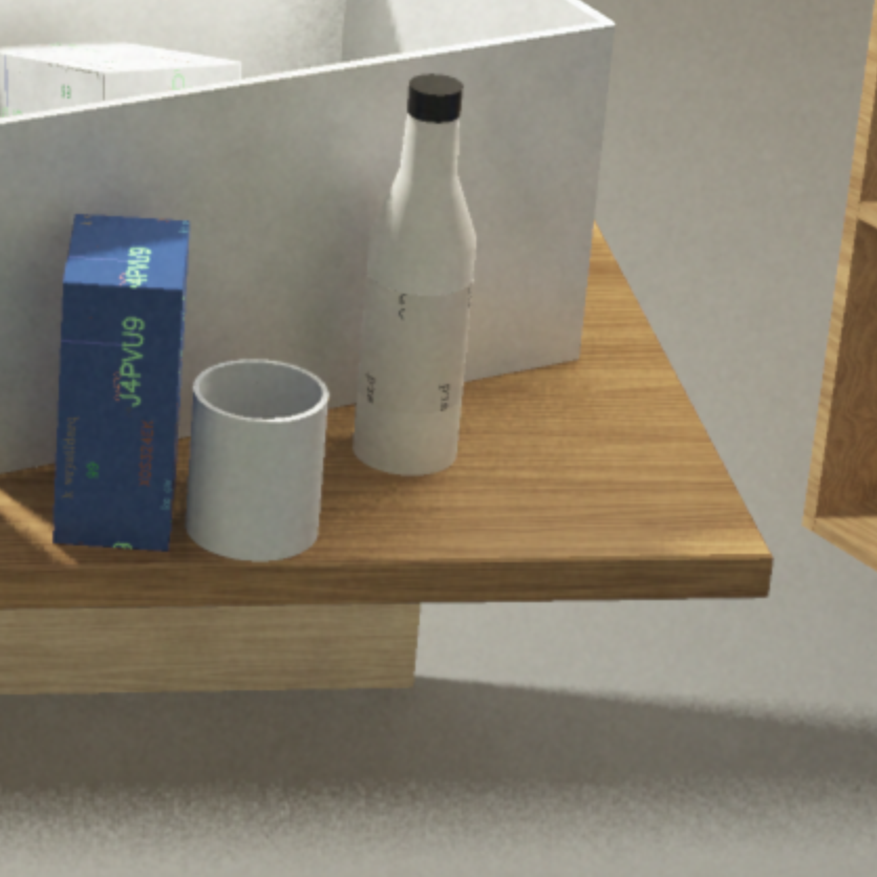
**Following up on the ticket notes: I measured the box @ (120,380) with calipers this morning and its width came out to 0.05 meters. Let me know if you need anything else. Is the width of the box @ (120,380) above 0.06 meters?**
Nope

